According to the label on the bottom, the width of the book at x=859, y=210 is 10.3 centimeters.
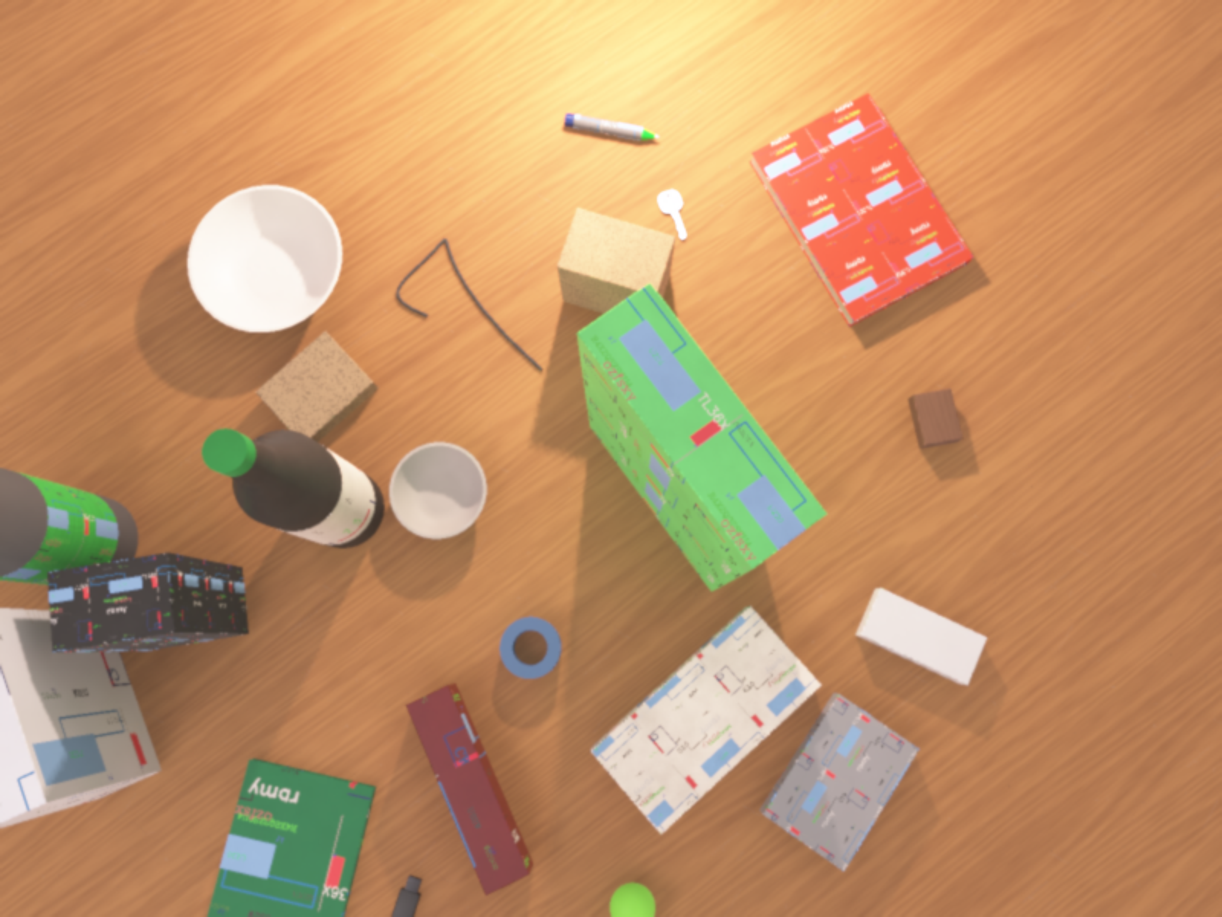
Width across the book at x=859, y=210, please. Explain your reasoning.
Actual size = 10.3 cm (from the question)
Answer: 10.3 cm
